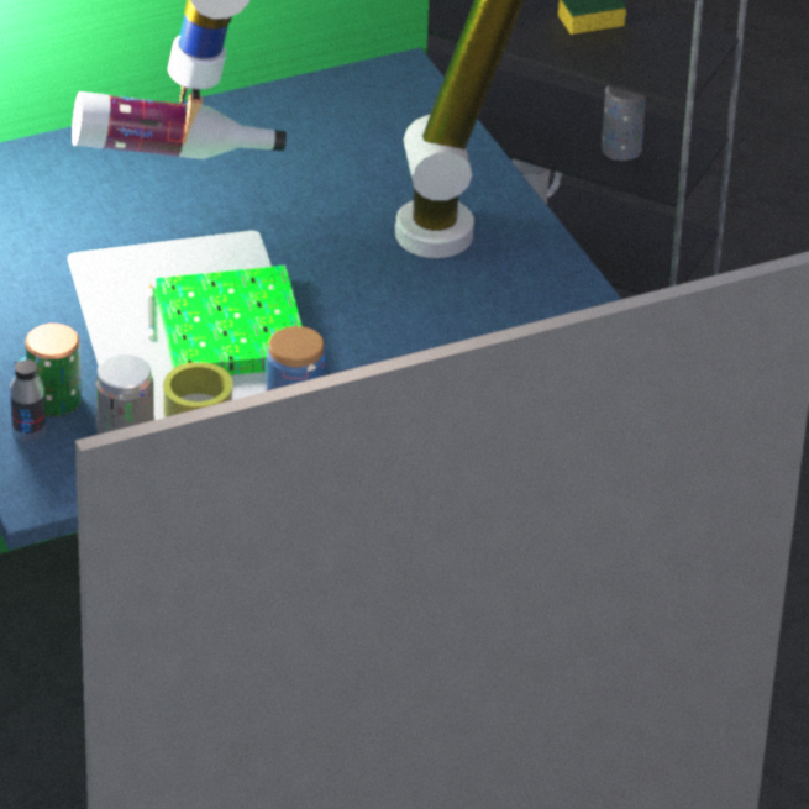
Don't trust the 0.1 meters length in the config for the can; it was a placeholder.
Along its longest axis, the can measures 0.13 meters.
